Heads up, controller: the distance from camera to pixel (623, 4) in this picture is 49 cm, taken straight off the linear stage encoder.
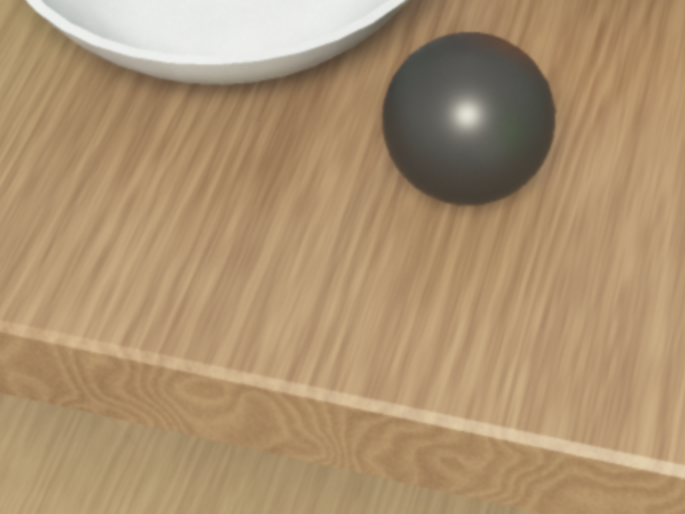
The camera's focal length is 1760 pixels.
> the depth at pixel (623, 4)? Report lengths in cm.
49 centimeters
